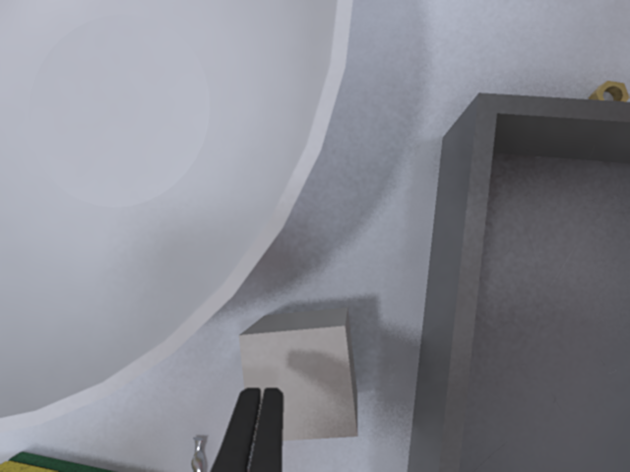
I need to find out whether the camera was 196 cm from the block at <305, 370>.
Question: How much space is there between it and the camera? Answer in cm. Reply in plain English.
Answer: The z-distance from the camera to the block at <305, 370> is 11.7 cm.

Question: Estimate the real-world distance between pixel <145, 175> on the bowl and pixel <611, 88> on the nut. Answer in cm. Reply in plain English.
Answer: From pixel <145, 175> on the bowl to pixel <611, 88> on the nut it is 17.7 cm.

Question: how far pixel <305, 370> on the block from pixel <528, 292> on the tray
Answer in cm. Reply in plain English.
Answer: Pixel <305, 370> on the block and pixel <528, 292> on the tray are 8.5 cm apart.

